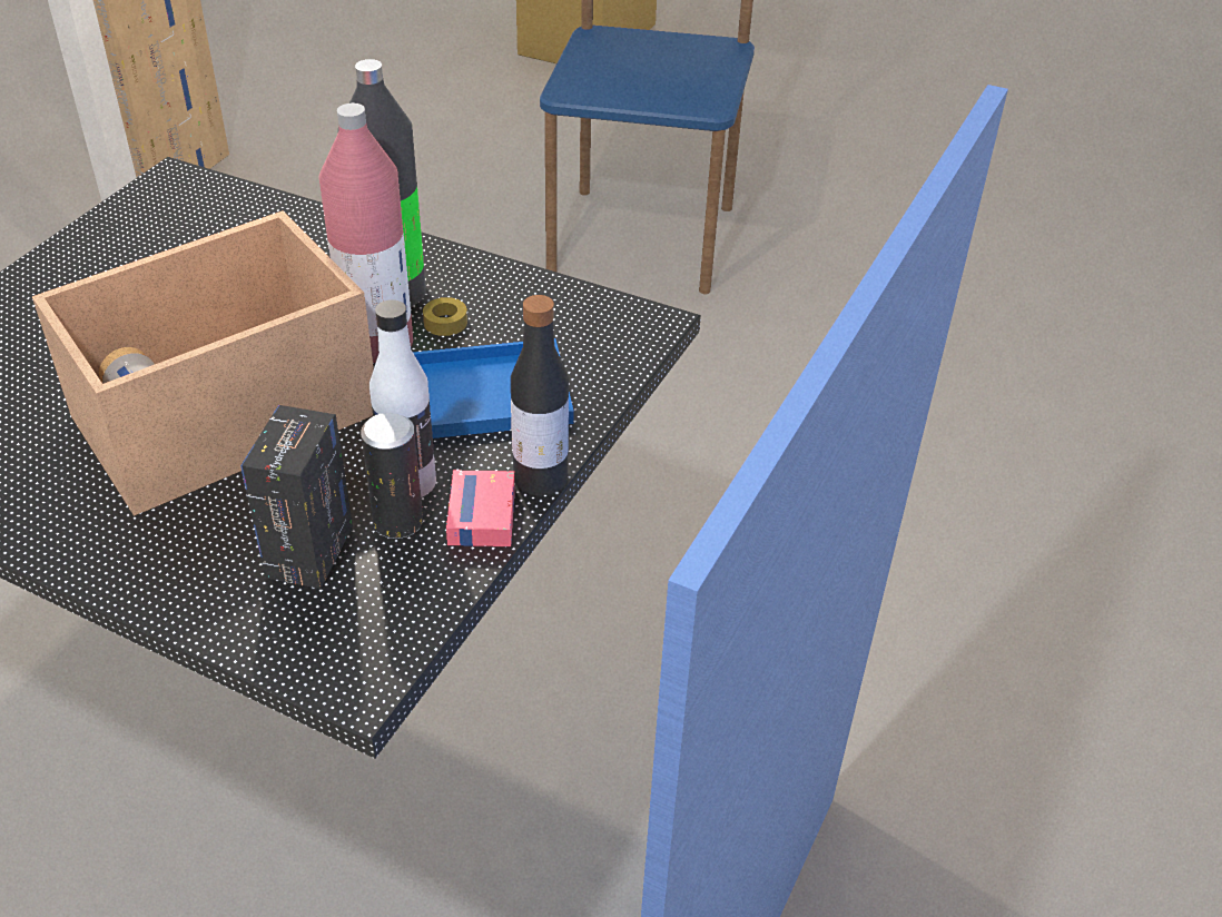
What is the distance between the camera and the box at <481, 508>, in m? 1.38 m
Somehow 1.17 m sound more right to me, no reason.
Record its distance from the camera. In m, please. 1.38 m
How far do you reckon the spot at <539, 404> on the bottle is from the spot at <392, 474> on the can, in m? 0.16 m
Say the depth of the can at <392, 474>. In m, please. 1.32 m
